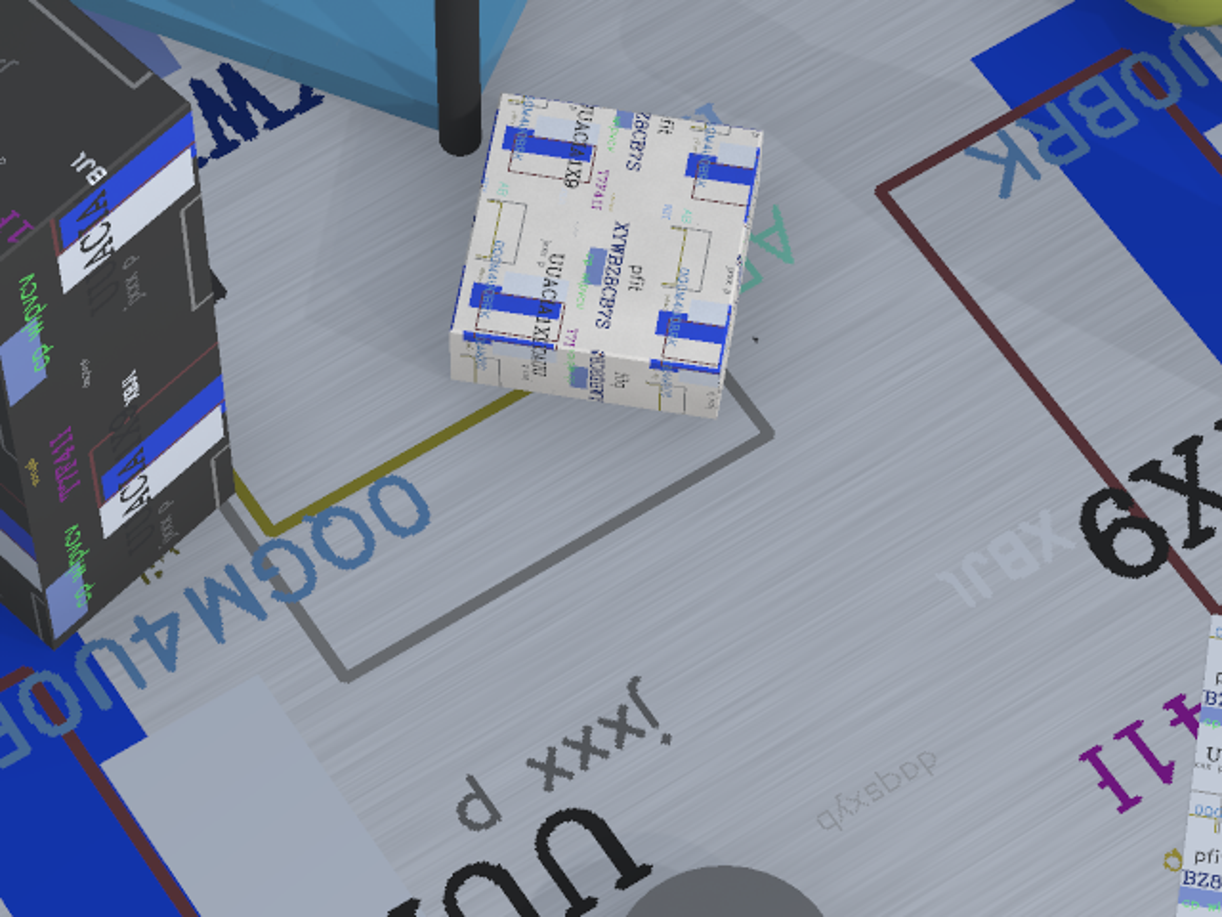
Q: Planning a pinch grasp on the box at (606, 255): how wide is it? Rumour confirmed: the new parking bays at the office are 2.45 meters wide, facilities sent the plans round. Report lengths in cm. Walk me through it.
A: Depth ≈ 140.6 cm
Endpoints: (470, 234), (741, 275)
Size in the image = √((741 − 470)² + (275 − 234)²) = 274 px
Focal length ≈ 4950 px
Actual size = depth × size in the image / focal length = 140.6 × 274 / 4950 = 7.8 cm
